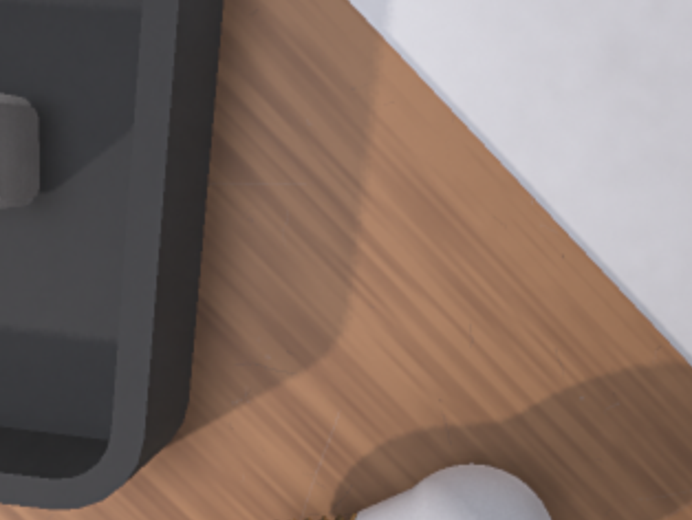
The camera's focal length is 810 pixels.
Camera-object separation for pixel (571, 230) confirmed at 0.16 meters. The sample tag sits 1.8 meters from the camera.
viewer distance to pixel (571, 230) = 0.16 meters.
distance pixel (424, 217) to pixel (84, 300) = 0.07 meters.
